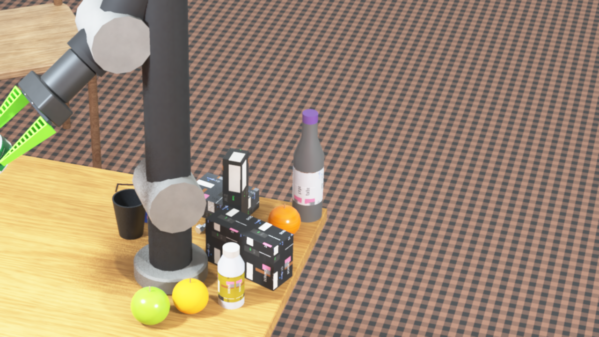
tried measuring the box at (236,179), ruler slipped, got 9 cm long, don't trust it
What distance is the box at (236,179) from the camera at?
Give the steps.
Actual size ~ 11.7 cm
Endpoints: (235, 148), (235, 208)
Size in the image = 208 - 148 = 60 px
Focal length ~ 1420 px
Depth = focal length * actual size / size in the image = 1420 * 11.7 / 60 = 276.9 cm
